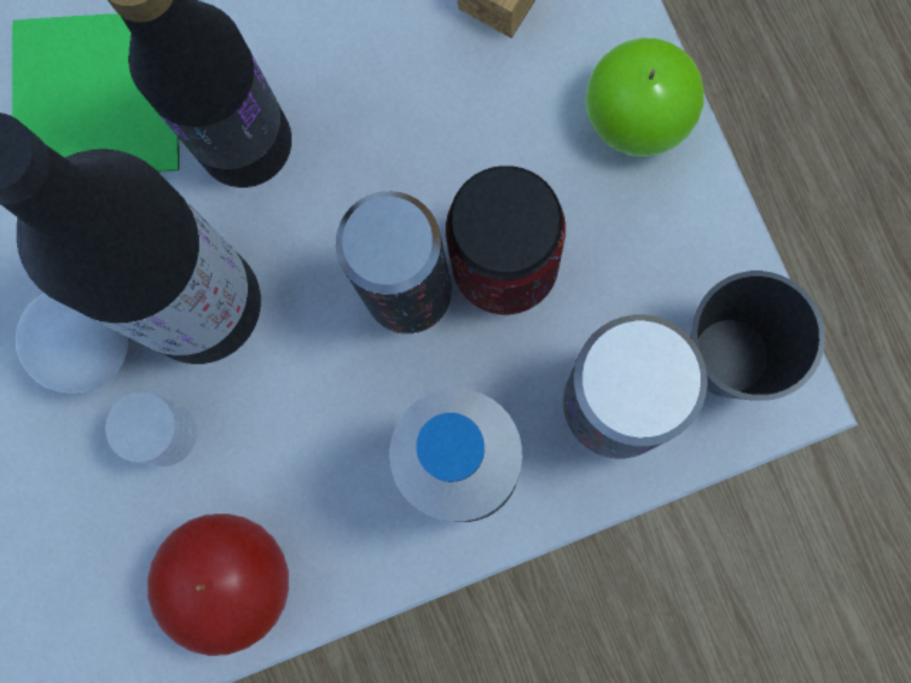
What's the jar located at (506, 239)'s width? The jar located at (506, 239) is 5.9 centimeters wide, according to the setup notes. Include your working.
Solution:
Actual size: about 5.9 cm (your figure)
Answer: 5.9 cm
